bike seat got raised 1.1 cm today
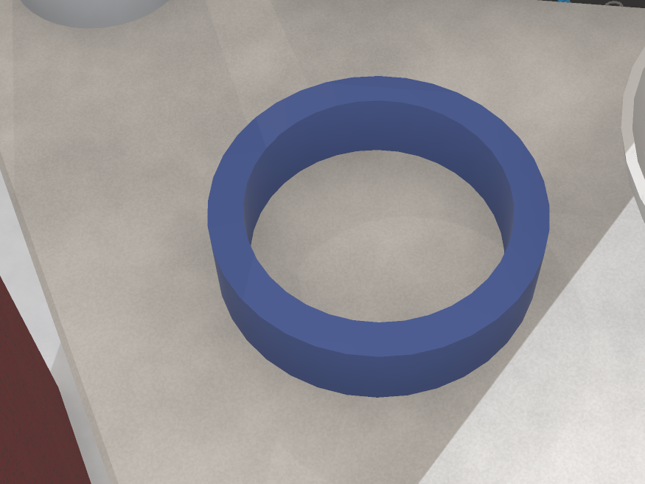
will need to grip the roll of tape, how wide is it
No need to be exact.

~9 cm.

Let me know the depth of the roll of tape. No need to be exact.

~33 cm.

